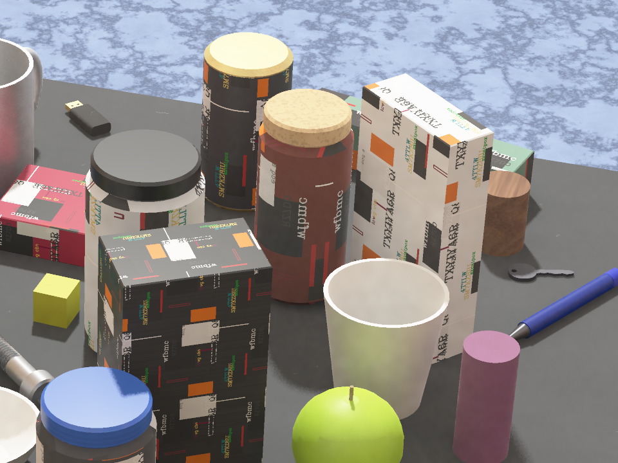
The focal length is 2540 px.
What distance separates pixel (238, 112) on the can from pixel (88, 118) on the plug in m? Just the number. 0.18
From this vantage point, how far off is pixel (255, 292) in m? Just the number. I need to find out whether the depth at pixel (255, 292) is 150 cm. 1.57
